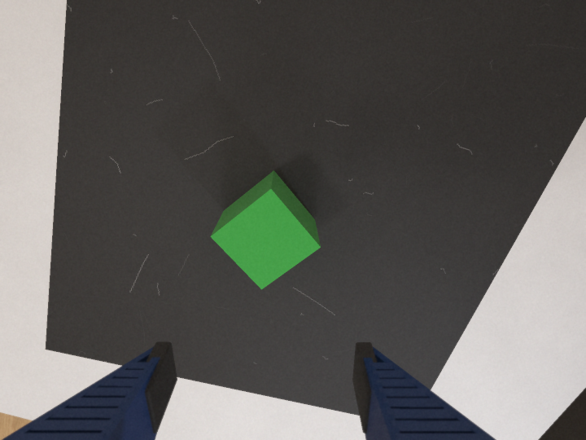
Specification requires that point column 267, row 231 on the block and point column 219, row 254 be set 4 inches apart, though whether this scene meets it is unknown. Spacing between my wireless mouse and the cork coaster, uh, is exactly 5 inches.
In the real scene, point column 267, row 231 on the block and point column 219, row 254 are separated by 3 inches, point to point.
